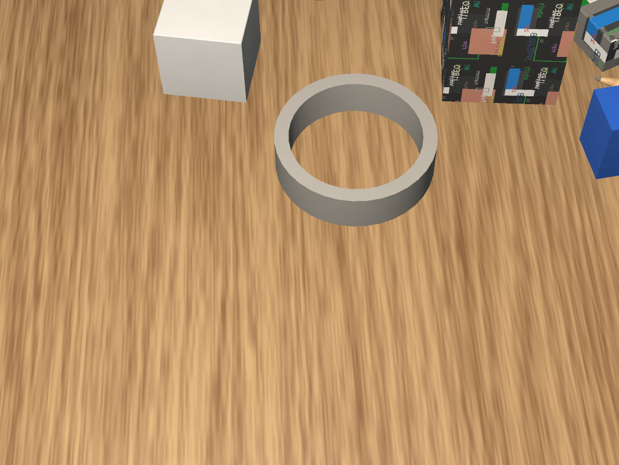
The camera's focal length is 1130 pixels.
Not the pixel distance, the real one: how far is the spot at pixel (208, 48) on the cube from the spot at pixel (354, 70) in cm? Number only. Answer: 9.9
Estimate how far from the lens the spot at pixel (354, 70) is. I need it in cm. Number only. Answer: 69.5
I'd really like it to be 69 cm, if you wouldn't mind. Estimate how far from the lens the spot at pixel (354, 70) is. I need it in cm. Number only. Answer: 69.5
